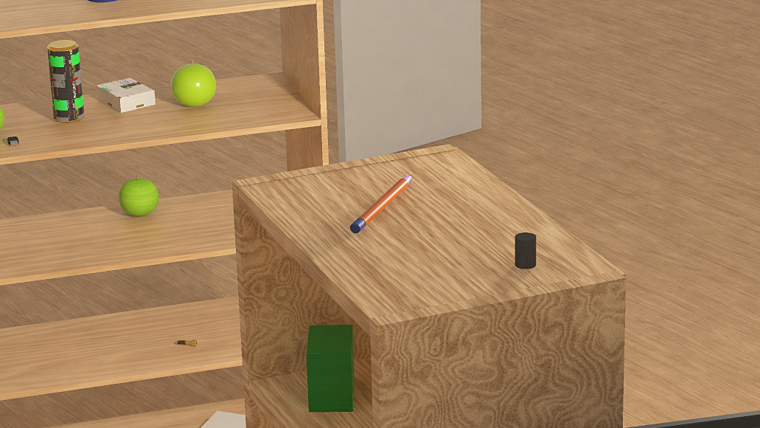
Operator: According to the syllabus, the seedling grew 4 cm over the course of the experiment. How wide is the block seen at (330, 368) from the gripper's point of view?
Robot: roughly 4 cm
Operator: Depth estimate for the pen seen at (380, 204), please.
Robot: roughly 182 cm
